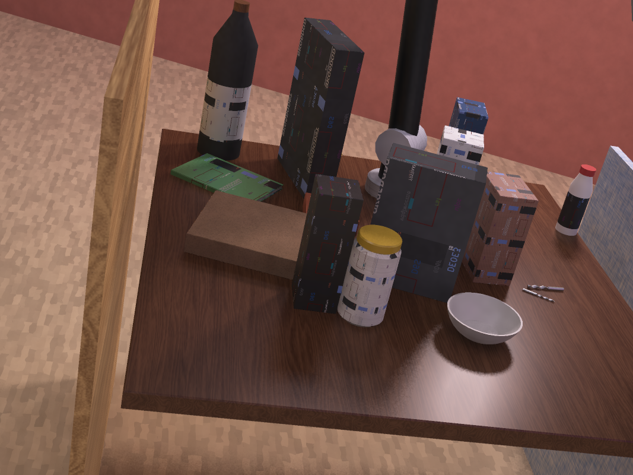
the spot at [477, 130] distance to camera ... 6ft
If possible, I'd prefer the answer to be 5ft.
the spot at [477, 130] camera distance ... 6ft
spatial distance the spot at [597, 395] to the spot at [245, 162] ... 3ft
